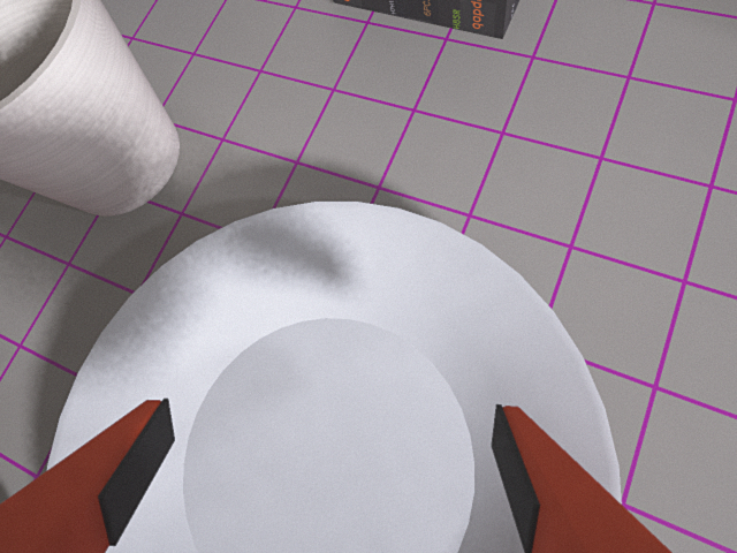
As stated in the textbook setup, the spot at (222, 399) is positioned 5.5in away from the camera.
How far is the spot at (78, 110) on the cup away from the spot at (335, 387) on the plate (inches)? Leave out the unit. 3.8
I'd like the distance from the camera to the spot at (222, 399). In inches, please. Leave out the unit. 5.5
